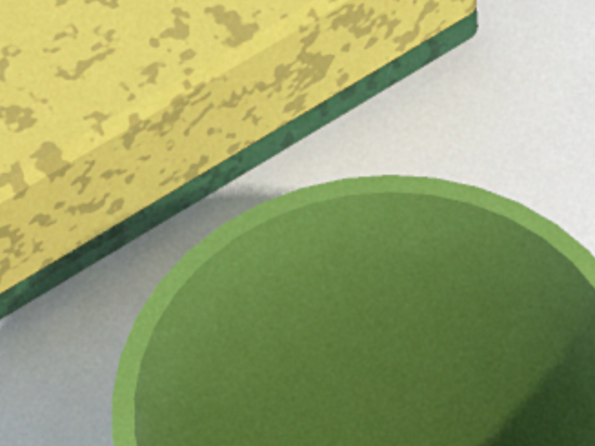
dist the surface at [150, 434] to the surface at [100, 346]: 0.08 metres.
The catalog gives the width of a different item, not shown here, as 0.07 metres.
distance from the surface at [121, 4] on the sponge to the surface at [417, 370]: 0.09 metres.
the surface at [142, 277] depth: 0.53 metres.
